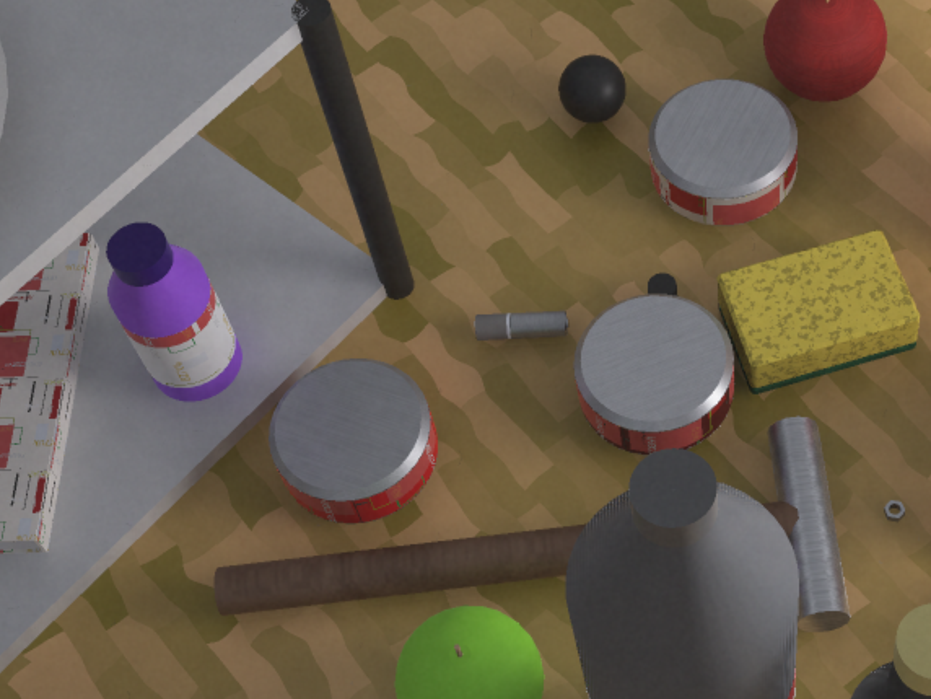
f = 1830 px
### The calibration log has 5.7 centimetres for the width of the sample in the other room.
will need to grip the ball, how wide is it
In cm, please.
3.9 centimetres

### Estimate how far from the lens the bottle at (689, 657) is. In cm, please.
65.5 centimetres

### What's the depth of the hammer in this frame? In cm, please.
92.4 centimetres

